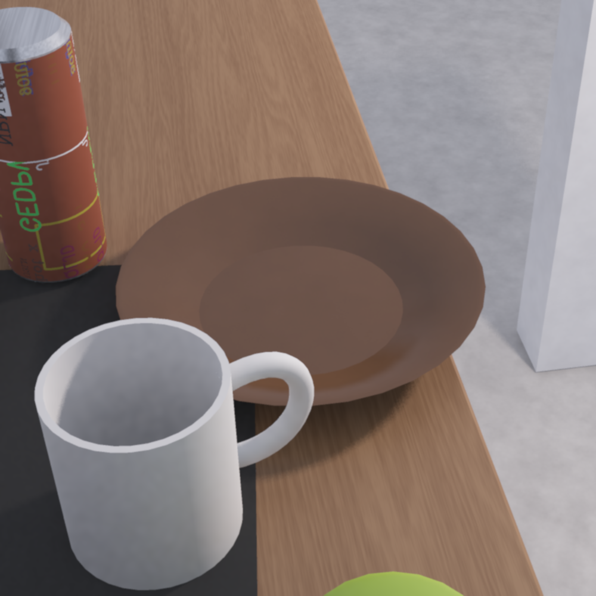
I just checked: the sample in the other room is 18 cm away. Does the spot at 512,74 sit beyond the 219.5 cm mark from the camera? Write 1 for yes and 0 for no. 1
